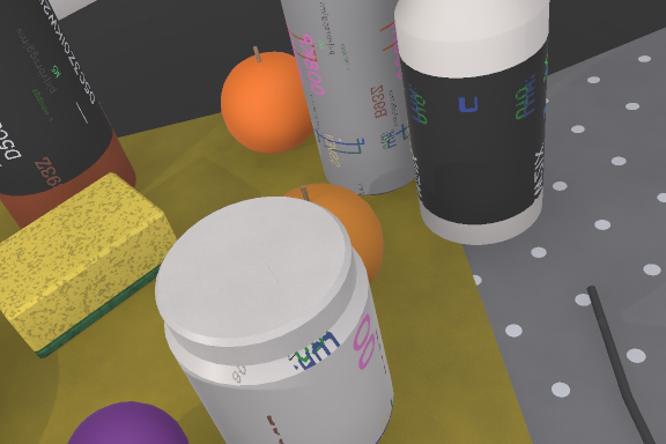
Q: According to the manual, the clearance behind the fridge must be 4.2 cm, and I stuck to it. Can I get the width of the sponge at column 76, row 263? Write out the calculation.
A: Depth ≈ 37.6 cm
Edge pixels: (4, 313), (154, 204)
Size in the image = √((154 - 4)² + (313 - 204)²) = 185 px
Focal length ≈ 690 px
Real size = depth · size in the image / focal length = 37.6 · 185 / 690 = 10.1 cm
